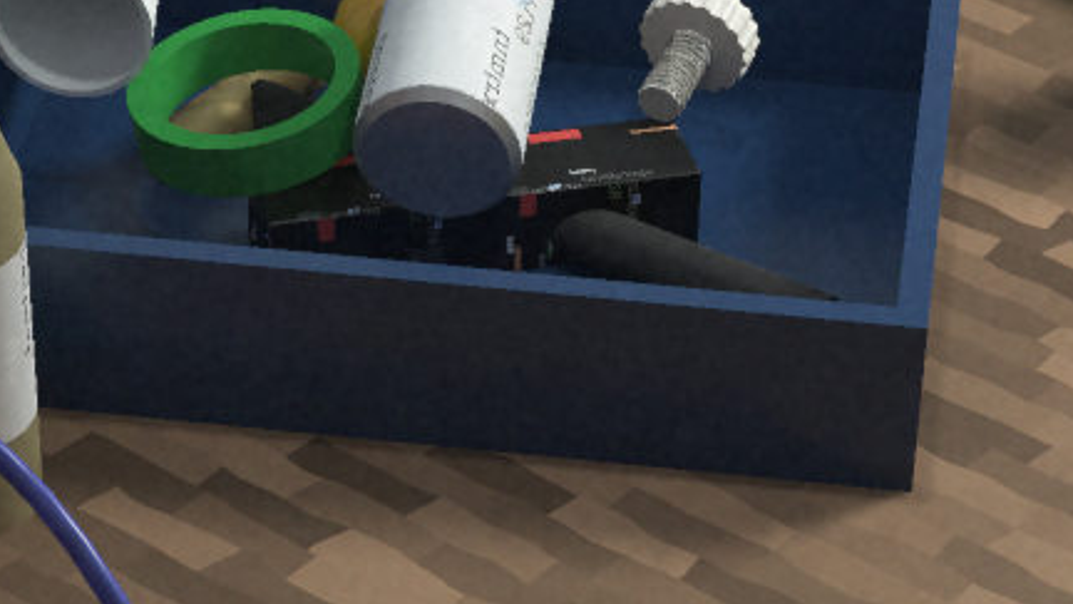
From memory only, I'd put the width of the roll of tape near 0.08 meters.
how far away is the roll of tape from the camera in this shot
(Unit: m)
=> About 1.63 meters
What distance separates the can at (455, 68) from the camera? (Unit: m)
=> About 1.5 meters
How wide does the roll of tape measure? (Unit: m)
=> About 0.09 meters
